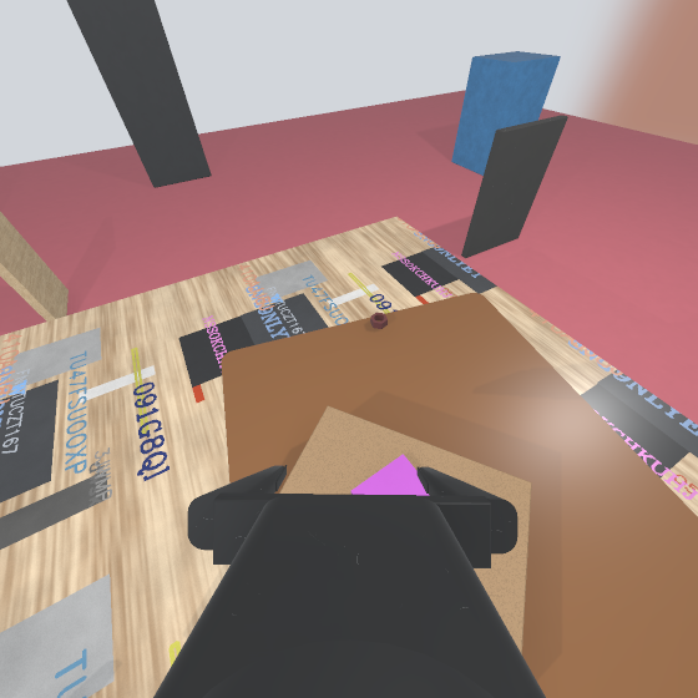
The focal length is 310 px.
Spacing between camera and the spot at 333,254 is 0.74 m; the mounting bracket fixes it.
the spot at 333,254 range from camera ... 0.74 m
